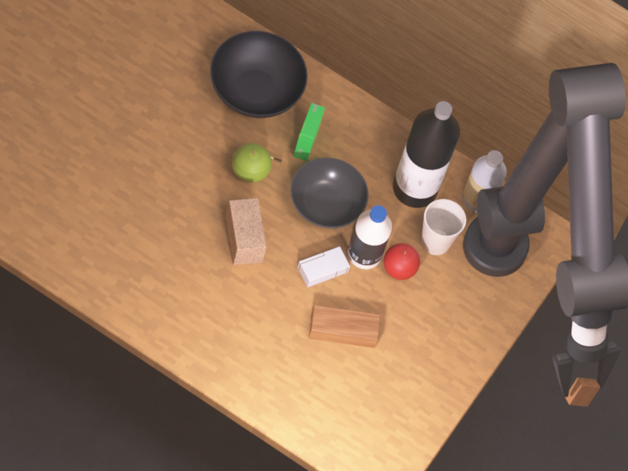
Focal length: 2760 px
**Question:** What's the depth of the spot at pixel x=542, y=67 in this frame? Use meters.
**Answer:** Roughly 5.56 meters.

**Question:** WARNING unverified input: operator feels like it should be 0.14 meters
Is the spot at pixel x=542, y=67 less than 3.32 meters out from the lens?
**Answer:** Nope.

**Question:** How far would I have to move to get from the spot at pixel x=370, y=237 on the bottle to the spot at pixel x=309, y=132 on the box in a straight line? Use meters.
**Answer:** Roughly 0.26 meters.

